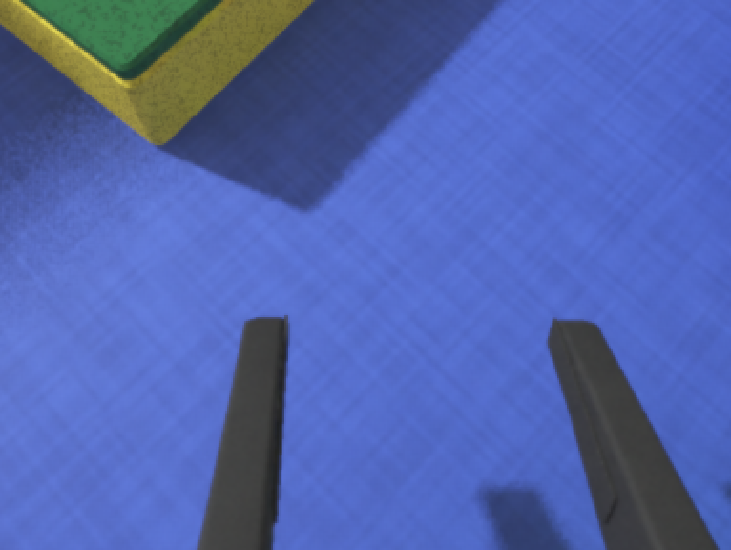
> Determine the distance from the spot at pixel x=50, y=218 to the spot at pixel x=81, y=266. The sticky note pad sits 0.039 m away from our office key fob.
0.015 m
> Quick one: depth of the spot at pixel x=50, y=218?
0.18 m
